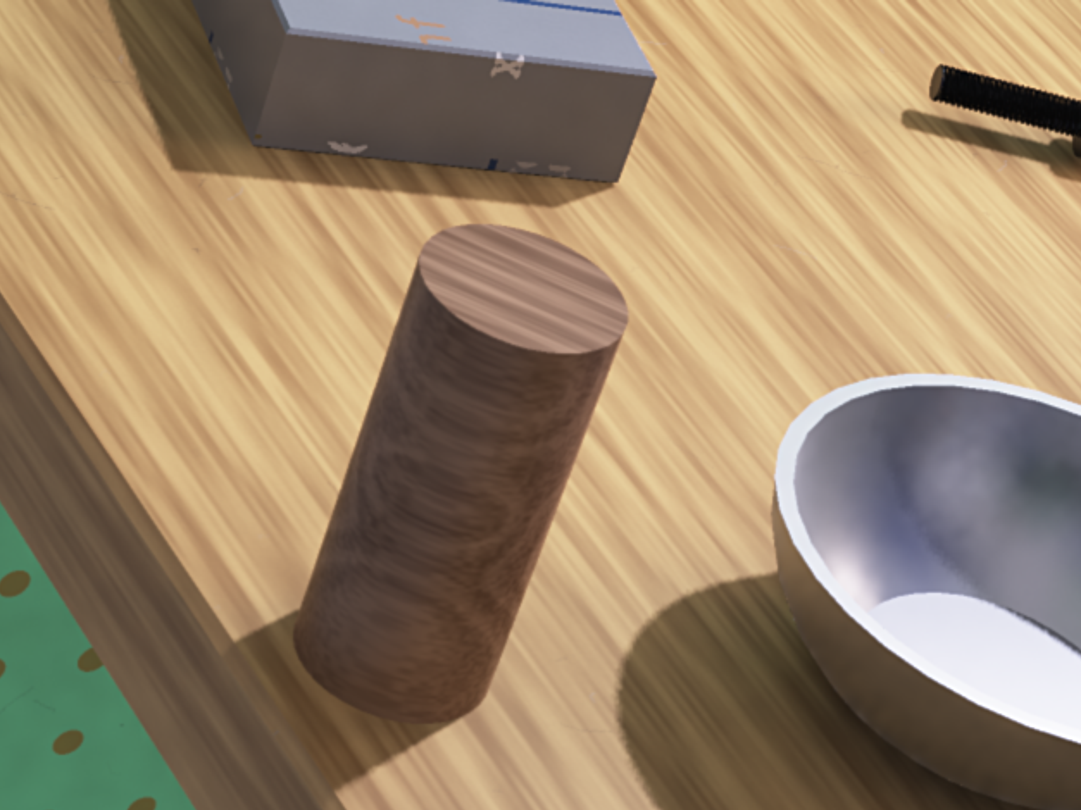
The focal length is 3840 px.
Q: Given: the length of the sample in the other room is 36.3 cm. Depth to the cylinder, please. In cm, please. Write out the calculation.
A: Actual size: about 7.6 cm
Edges: (377, 716), (541, 236)
Size in the image = sqrt((541 - 377)^2 + (716 - 236)^2) = 507 px
Depth = focal length * actual size / size in the image = 3840 * 7.6 / 507 = 57.6 cm
